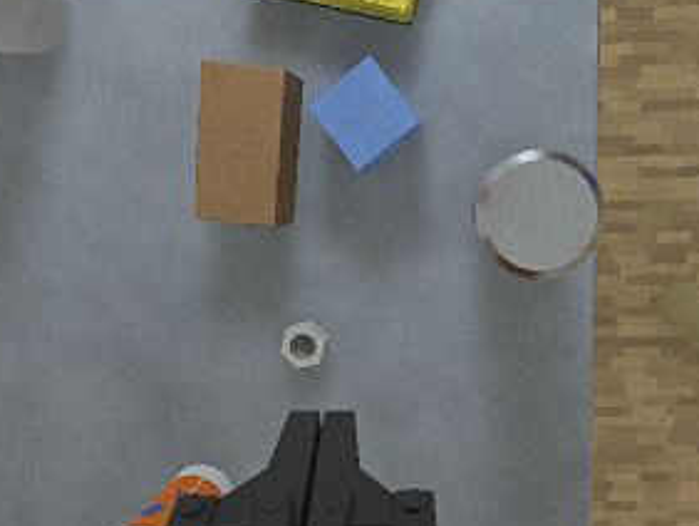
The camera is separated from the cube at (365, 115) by 34 cm.
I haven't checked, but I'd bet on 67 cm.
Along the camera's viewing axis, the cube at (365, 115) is 34 cm out.
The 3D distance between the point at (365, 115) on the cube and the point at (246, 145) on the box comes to 7 cm.
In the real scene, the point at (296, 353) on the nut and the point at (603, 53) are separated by 88 cm, point to point.
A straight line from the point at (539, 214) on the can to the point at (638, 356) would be 96 cm long.
